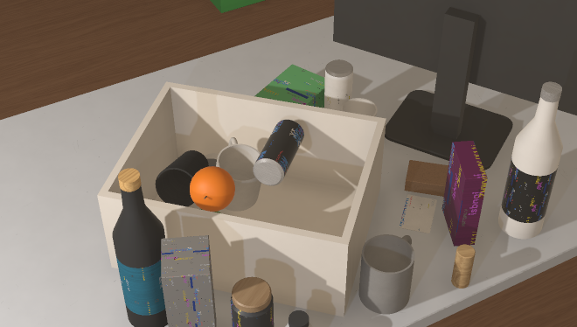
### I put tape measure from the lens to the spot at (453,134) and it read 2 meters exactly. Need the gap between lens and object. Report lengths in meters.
2 meters

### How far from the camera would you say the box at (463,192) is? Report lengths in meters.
about 1.69 meters

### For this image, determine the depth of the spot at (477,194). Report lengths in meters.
about 1.7 meters

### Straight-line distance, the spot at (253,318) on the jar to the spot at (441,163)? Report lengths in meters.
about 0.65 meters

